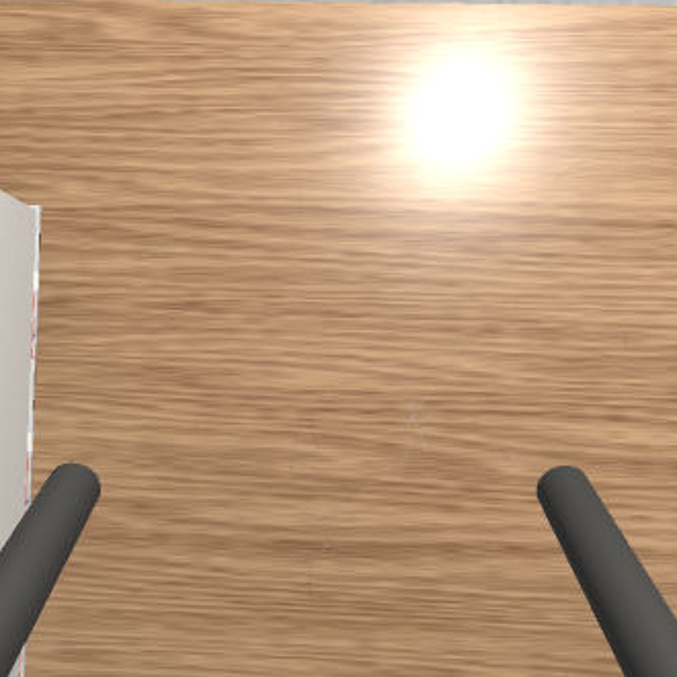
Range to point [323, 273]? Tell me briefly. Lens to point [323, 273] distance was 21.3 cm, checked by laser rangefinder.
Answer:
The camera is separated from point [323, 273] by 21.3 cm.
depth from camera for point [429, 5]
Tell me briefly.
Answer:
The z-distance from the camera to point [429, 5] is 22 cm.
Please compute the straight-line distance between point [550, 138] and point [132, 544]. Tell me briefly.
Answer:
The segment joining point [550, 138] and point [132, 544] has a length of 20.8 cm.
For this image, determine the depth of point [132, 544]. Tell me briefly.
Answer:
The z-distance from the camera to point [132, 544] is 20.7 cm.
